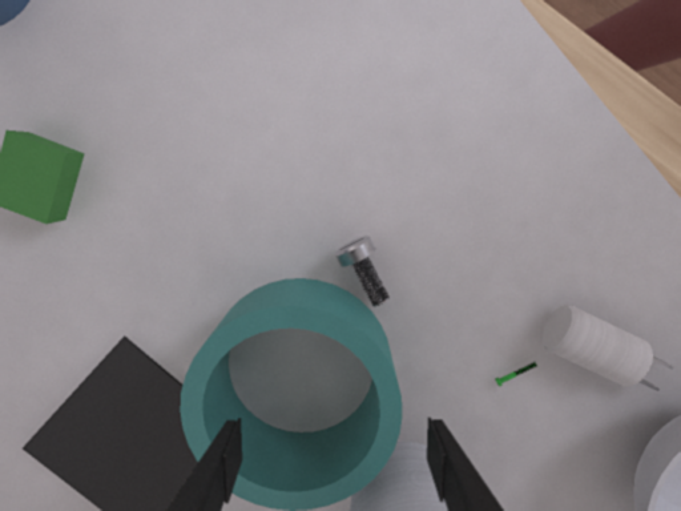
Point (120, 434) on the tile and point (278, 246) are 134 mm apart.
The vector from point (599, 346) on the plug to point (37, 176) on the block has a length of 270 mm.
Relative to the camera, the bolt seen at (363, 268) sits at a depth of 231 mm.
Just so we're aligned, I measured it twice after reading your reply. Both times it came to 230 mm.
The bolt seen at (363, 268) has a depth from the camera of 230 mm.
